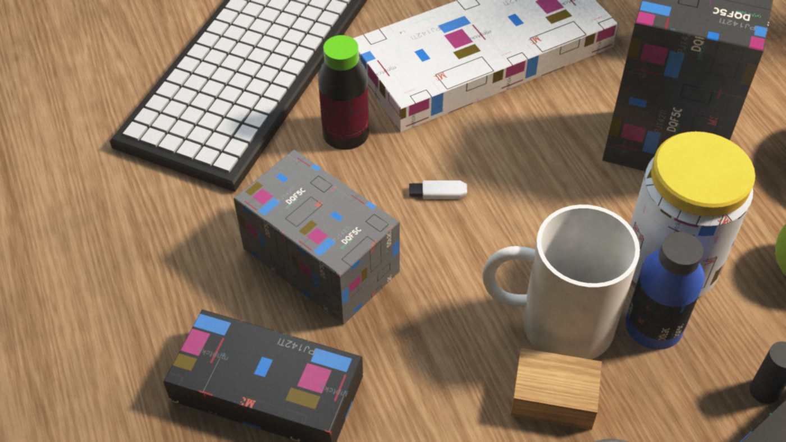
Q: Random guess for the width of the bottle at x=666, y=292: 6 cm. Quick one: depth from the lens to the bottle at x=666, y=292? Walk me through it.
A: Actual size ≈ 4.5 cm
Edges: (638, 278), (695, 301)
Size in the image = √((695 − 638)² + (301 − 278)²) = 61 px
Focal length ≈ 1040 px
Distance = focal length × actual size / size in the image = 1040 × 4.5 / 61 = 76.7 cm
